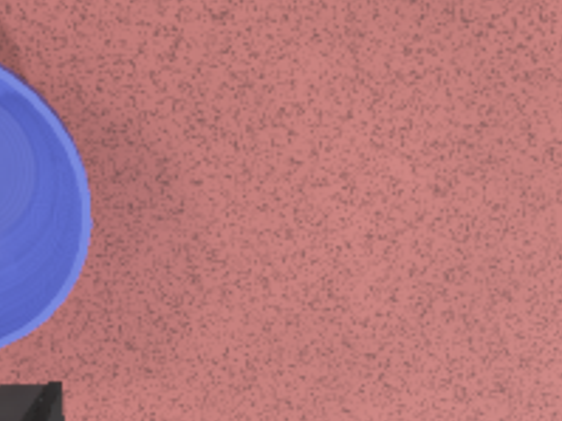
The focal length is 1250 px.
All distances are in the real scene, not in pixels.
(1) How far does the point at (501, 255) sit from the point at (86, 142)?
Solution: 158 mm
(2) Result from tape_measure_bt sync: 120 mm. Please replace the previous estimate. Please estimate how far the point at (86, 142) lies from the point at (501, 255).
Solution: 120 mm
